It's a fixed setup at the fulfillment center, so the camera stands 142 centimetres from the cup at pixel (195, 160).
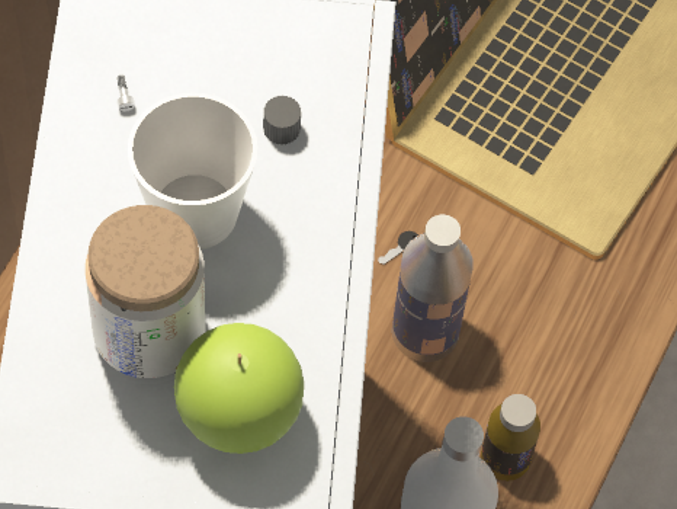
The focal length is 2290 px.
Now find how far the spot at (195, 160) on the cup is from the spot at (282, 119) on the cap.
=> 6 centimetres
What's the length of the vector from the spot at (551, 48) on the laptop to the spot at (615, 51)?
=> It comes to 6 centimetres.
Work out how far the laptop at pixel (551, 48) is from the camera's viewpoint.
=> 215 centimetres from the camera.
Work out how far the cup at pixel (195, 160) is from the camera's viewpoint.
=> That's 142 centimetres.
